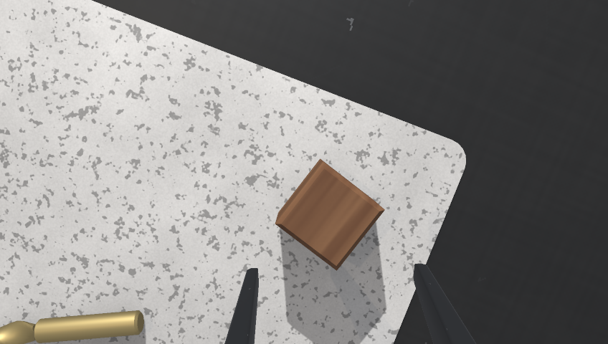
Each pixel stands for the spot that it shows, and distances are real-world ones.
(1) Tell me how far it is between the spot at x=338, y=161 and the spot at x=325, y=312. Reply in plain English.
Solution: Around 5.9 centimetres.
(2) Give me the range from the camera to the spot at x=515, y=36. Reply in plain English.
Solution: About 17.5 centimetres from the camera.
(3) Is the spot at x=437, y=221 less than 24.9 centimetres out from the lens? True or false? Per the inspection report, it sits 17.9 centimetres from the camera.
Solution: true
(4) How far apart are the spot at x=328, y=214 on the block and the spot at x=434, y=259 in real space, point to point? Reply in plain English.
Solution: I get 5.5 centimetres.
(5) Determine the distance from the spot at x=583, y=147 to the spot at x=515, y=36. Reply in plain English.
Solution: It comes to 5 centimetres.
